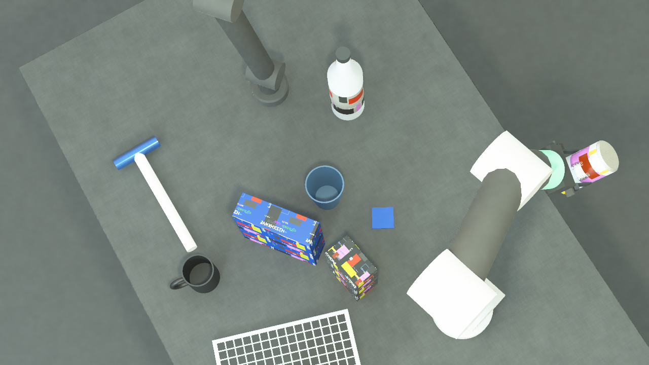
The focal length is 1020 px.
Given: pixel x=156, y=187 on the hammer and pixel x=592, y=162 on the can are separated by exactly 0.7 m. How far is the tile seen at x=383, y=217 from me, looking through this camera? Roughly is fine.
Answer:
1.7 m.
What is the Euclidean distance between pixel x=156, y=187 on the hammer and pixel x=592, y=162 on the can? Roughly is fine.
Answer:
0.7 m.
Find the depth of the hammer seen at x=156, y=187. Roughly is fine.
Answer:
1.7 m.
